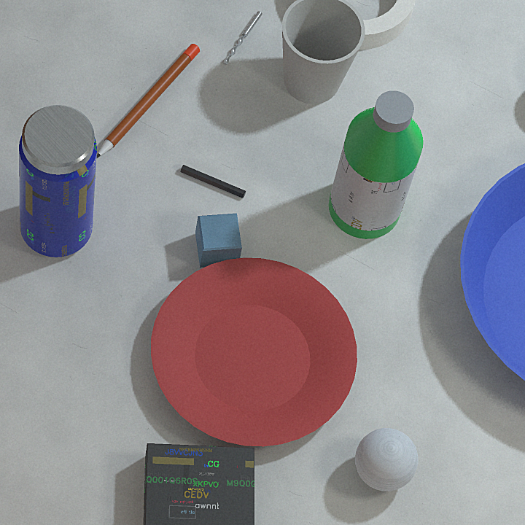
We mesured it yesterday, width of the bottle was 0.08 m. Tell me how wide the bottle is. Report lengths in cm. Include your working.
Physical span = 8.0 cm (as stated)
So the width is 8.0 cm.
